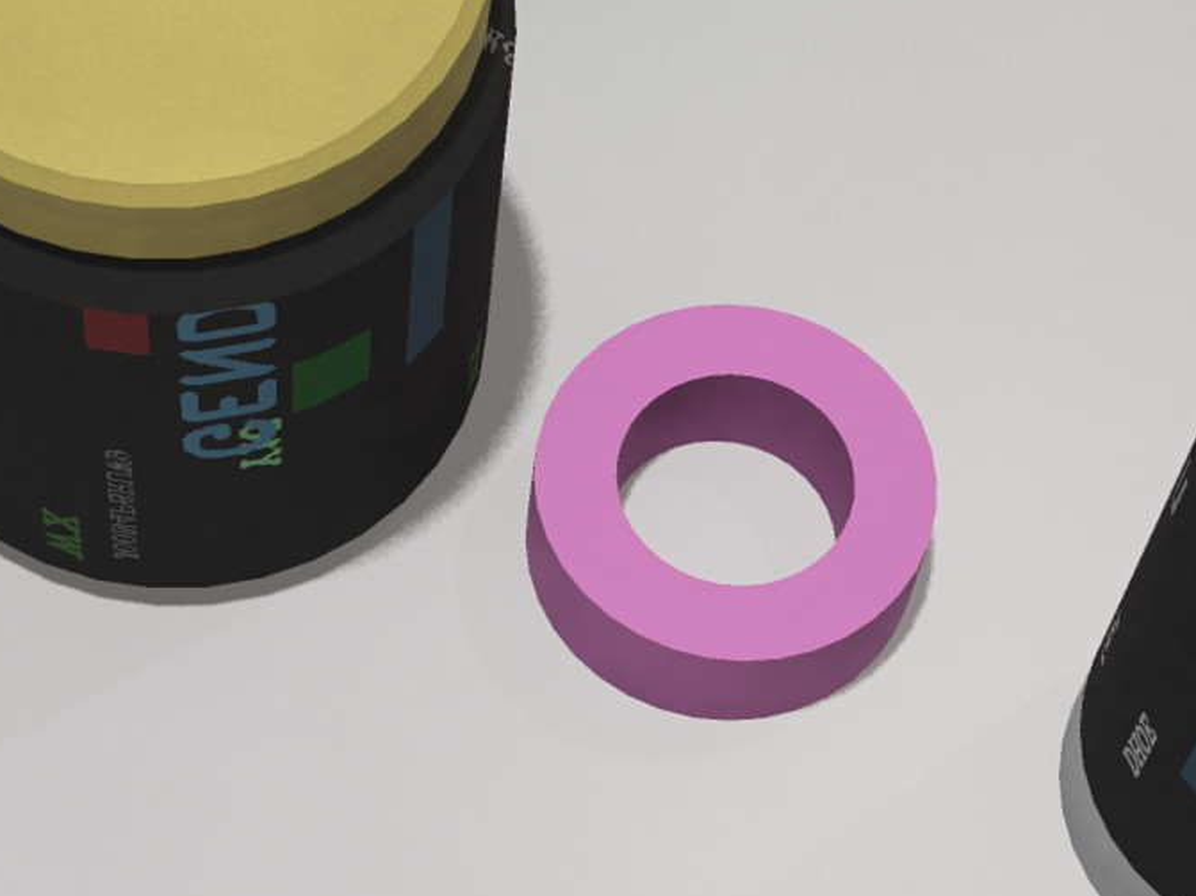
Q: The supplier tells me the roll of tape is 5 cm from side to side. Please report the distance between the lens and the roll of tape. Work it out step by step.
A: Actual span = 5.0 cm (your figure)
Endpoints: (533, 466), (922, 558)
Span in the image = √((922 − 533)² + (558 − 466)²) = 400 px
Focal length ≈ 3750 px
Distance from the camera = focal length × actual span ÷ span in the image = 3750 × 5.0 ÷ 400 = 46.9 cm
